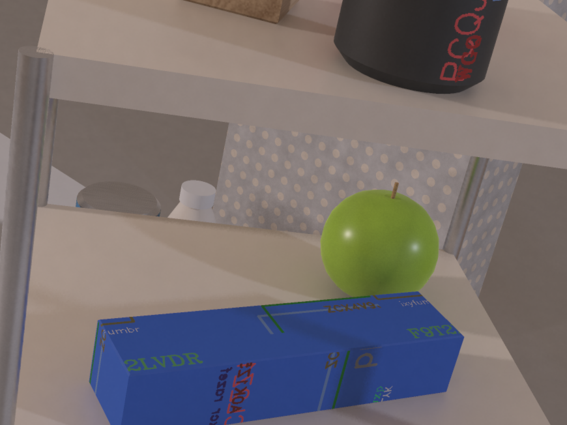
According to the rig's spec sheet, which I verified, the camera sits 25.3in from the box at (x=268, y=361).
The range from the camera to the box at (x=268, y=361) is 25.3in.
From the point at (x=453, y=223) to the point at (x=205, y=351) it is 14.5in.
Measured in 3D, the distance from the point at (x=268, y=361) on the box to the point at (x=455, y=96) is 8.1in.
